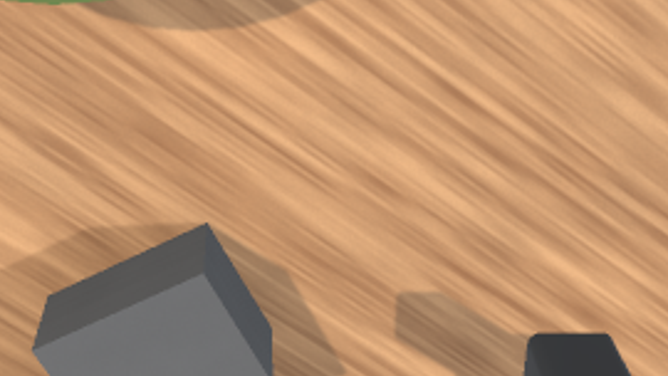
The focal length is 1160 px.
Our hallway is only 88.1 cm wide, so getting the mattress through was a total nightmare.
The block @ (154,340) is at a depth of 30.7 cm.
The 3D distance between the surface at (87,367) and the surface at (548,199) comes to 13.5 cm.
